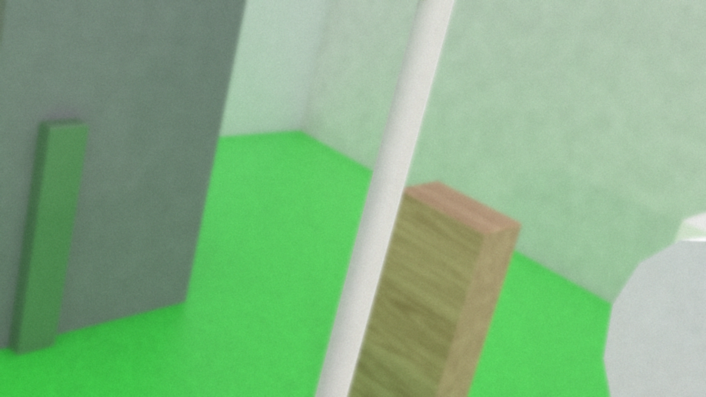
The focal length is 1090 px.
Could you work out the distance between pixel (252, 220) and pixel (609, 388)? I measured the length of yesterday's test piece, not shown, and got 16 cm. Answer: 275 cm.
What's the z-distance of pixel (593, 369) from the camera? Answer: 279.4 cm.
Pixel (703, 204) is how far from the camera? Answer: 299.4 cm.
